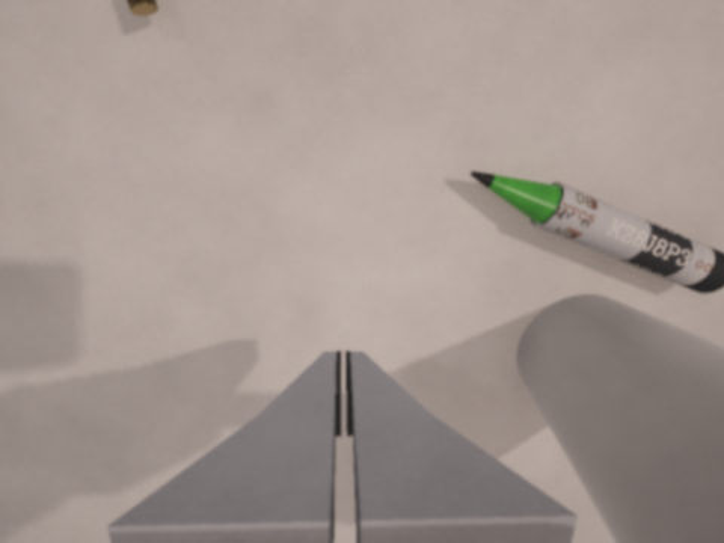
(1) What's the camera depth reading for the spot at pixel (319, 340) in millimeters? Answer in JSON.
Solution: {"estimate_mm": 154}
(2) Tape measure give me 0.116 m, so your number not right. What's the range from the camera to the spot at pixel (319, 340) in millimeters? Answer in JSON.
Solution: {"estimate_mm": 116}
